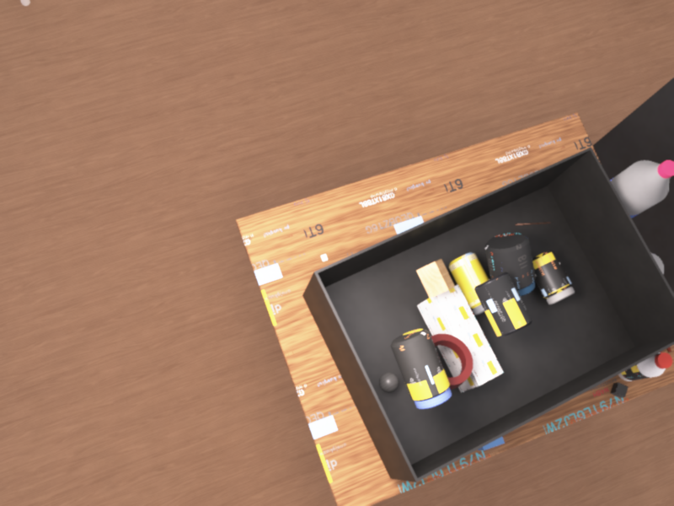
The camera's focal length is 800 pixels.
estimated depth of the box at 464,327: 158 centimetres.
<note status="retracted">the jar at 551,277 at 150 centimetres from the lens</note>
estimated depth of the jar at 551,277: 164 centimetres.
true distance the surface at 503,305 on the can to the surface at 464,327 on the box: 10 centimetres.
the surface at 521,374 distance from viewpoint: 165 centimetres.
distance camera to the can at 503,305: 152 centimetres.
